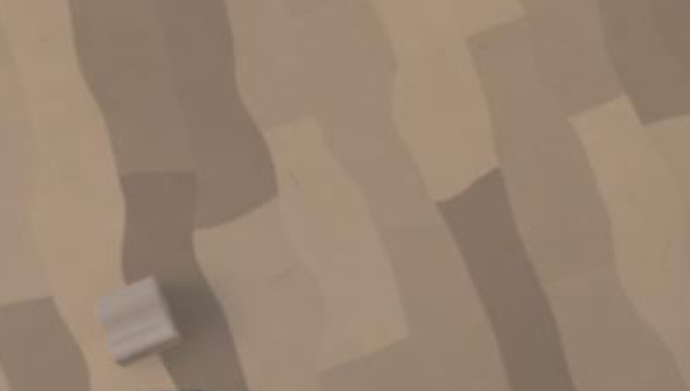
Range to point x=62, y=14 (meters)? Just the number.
0.269
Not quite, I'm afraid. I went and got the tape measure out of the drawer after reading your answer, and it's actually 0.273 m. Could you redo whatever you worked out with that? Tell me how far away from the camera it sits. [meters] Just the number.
0.273
